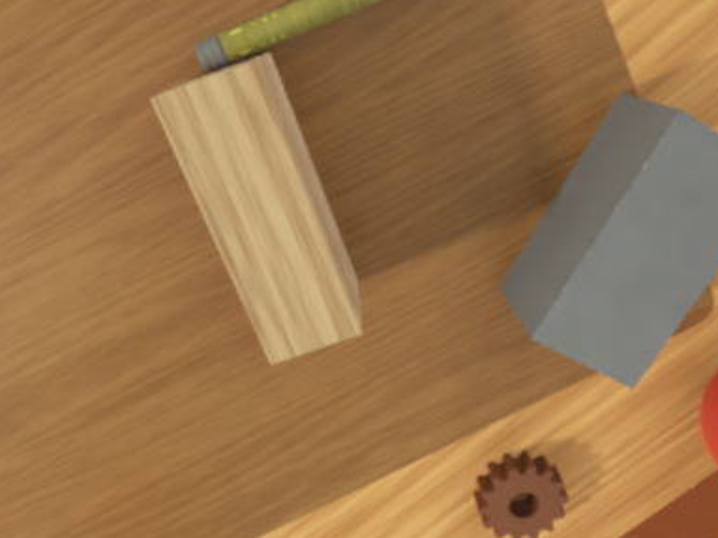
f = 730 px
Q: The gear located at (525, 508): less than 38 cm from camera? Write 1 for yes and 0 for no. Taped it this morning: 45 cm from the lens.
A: 0
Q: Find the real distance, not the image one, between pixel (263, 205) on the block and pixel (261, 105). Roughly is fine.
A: 4 cm.
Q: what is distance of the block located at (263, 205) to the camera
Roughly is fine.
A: 32 cm.
